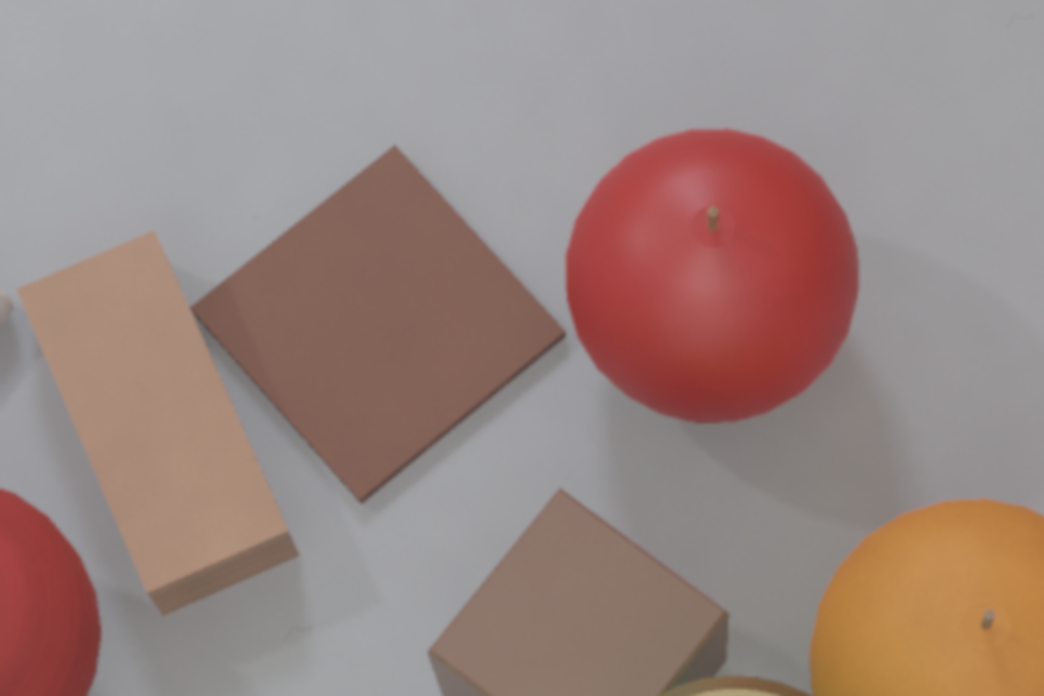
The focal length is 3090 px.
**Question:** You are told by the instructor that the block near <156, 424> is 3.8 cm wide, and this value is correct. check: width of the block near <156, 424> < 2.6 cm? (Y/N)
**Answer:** N.

